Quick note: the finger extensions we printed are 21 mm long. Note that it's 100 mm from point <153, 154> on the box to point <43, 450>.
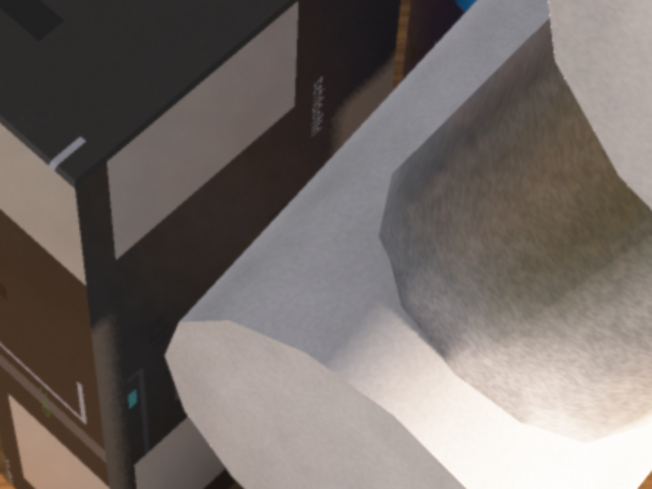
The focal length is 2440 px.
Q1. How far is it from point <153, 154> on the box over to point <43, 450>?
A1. 100 mm

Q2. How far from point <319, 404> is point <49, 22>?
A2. 76 mm

